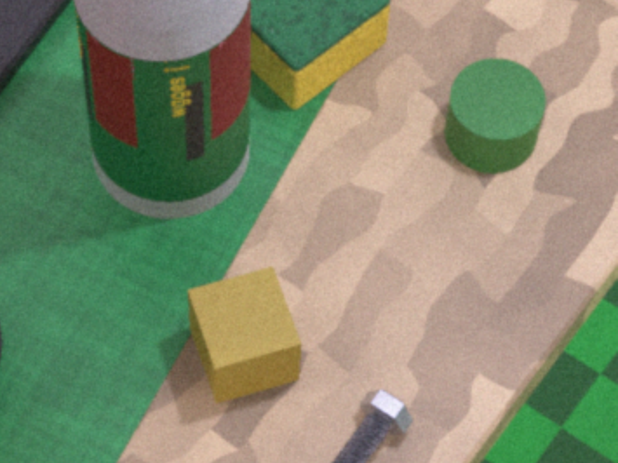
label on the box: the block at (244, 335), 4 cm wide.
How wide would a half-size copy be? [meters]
It works out to 0.02 meters.
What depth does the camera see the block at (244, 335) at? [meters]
The camera is 0.879 meters from the block at (244, 335).
